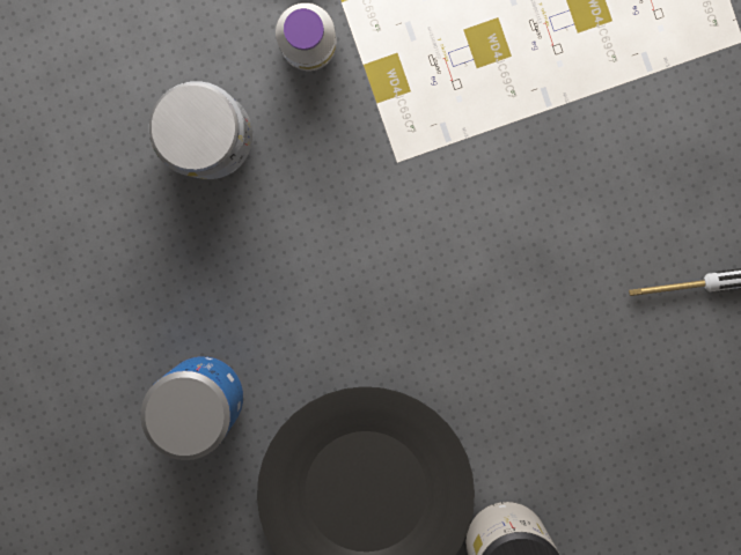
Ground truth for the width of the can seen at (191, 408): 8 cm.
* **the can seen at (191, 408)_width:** 8 cm
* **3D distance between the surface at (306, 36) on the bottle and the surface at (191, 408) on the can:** 37 cm
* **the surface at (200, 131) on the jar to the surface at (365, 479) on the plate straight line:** 41 cm
